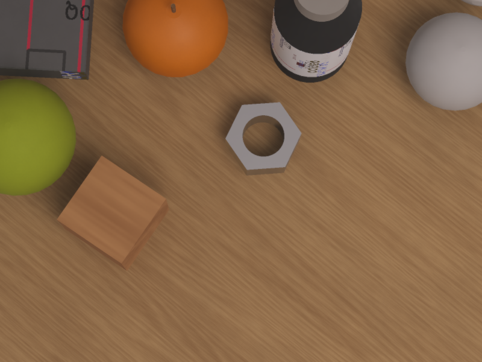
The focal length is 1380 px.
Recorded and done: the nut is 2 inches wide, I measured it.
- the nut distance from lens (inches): 36.8
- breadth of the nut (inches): 2
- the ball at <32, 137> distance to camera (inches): 34.6
